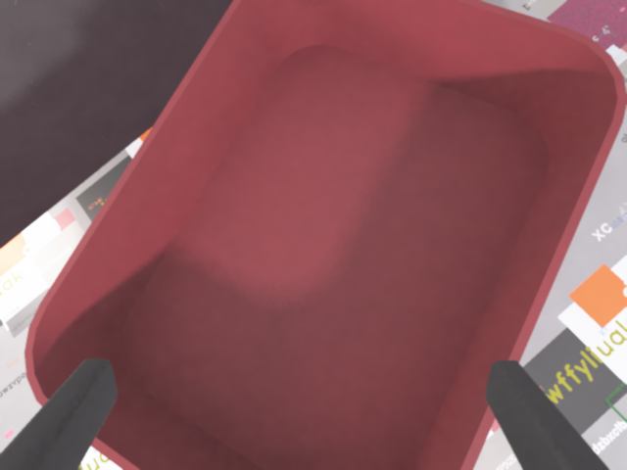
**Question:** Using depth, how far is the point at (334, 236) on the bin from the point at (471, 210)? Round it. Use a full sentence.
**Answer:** The segment joining the point at (334, 236) on the bin and the point at (471, 210) has a length of 0.1 m.

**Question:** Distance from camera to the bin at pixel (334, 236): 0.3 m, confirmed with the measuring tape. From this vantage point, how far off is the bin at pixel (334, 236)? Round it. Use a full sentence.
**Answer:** The camera sees the bin at pixel (334, 236) at a depth of 0.3 m.

